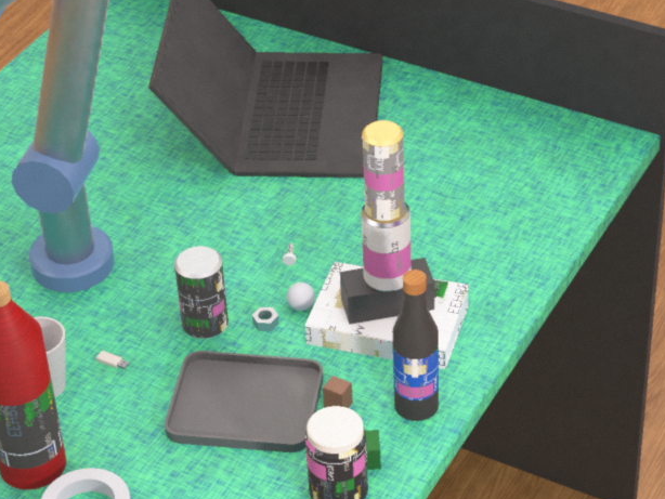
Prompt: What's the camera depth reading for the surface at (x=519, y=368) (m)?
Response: about 3.47 metres

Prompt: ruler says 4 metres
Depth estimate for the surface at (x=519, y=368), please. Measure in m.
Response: 4 metres

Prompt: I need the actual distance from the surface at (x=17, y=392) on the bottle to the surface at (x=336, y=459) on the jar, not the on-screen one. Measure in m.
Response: about 0.46 metres

